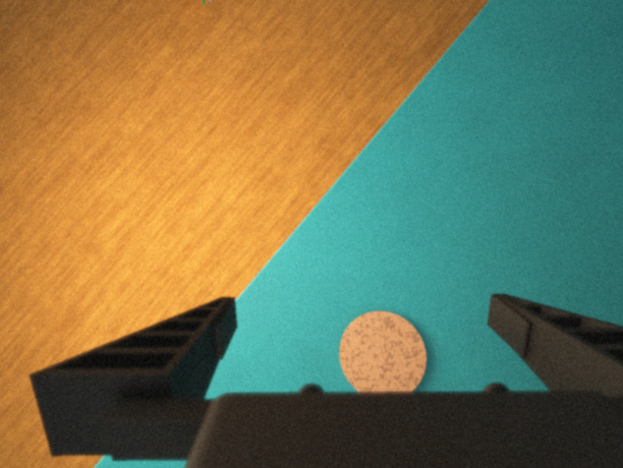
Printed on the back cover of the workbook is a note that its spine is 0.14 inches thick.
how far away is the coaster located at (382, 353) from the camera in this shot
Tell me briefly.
The coaster located at (382, 353) sits 12.3 inches from the camera.
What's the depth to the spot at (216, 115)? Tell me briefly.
The distance from the camera to the spot at (216, 115) is 50.7 inches.
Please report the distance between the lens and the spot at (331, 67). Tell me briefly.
The spot at (331, 67) has a depth from the camera of 49.3 inches.
